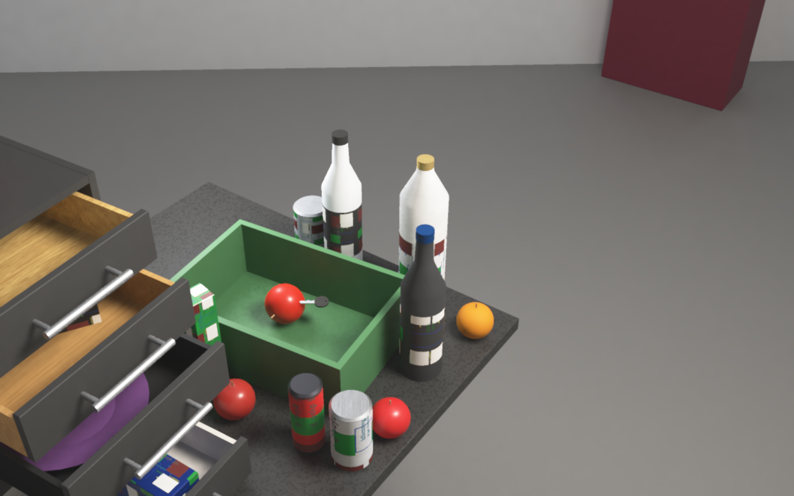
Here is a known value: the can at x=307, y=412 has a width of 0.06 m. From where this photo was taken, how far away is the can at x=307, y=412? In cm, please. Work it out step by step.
Real size = 6.0 cm (given)
Edges: (290, 414), (323, 411)
Apparent size = √((323 − 290)² + (414 − 411)²) = 33 px
Focal length ≈ 900 px
Distance from the camera = focal length × real size / apparent size = 900 × 6.0 / 33 = 163.6 cm
